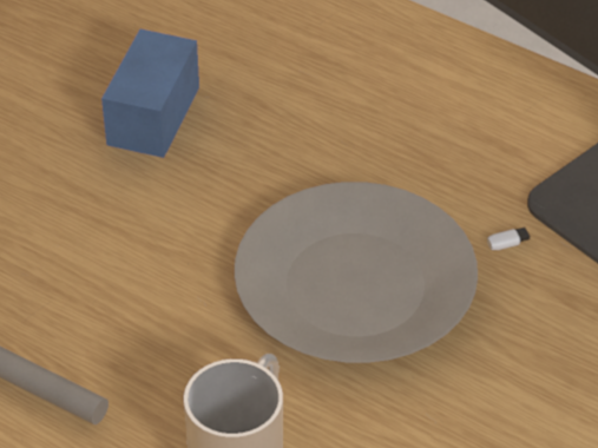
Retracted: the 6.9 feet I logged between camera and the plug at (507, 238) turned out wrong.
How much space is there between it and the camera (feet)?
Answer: 5.8 feet
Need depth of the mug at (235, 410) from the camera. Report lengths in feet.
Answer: 5.3 feet
